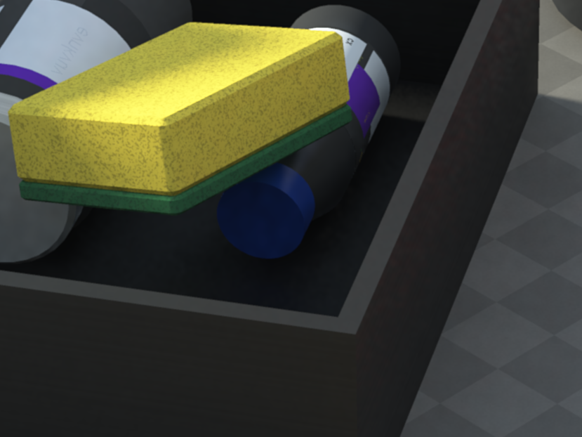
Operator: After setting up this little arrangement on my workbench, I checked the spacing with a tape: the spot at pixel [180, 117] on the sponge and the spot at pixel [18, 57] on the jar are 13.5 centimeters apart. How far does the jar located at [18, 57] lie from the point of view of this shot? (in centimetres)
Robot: 140.7 centimeters.
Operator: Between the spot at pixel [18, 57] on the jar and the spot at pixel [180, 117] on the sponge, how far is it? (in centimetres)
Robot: 13.5 centimeters.
